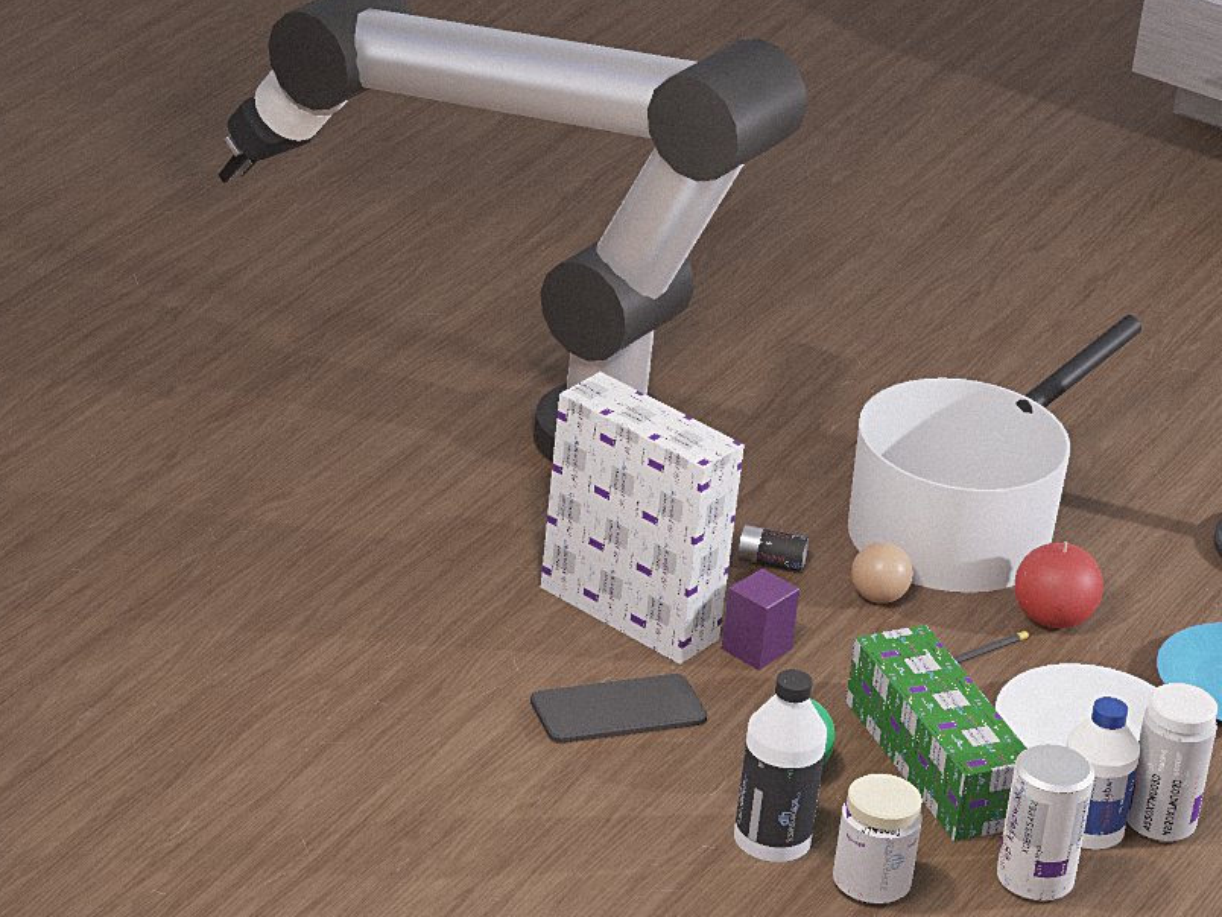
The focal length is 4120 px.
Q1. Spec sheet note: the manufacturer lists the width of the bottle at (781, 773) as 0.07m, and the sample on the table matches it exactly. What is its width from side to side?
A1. 0.07m

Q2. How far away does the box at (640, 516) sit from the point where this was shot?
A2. about 3.91m

